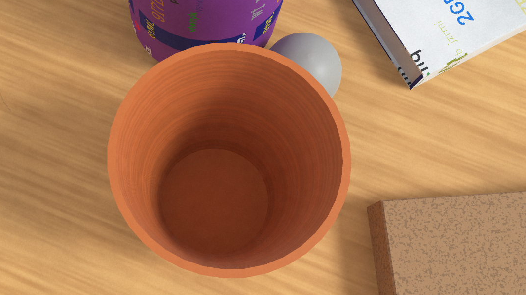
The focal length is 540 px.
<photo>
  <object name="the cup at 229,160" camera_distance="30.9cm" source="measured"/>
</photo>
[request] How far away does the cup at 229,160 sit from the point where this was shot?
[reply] 30.9cm
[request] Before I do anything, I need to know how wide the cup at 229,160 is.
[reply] 9.5cm
